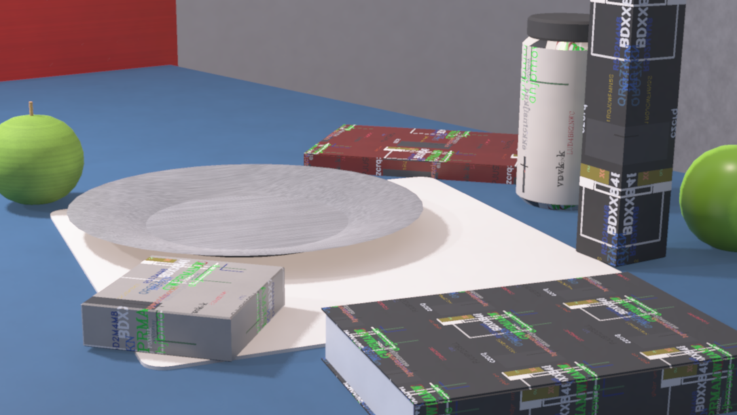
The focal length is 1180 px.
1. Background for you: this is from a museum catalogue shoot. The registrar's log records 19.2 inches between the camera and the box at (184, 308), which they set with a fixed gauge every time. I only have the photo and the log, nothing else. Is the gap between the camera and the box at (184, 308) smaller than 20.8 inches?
Yes.
